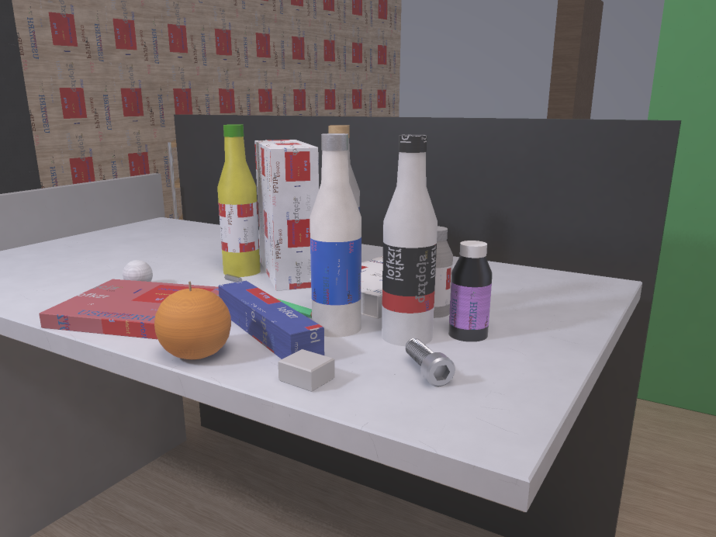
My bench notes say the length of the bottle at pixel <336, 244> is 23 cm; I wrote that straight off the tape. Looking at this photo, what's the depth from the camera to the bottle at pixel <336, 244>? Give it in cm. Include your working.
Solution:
Actual size ~ 23.0 cm, as given
Edges: (335, 133), (335, 337)
Size in pixels = 337 - 133 = 204 px
Focal length ~ 610 px
Distance = focal length * actual size / size in pixels = 610 * 23.0 / 204 = 68.8 cm
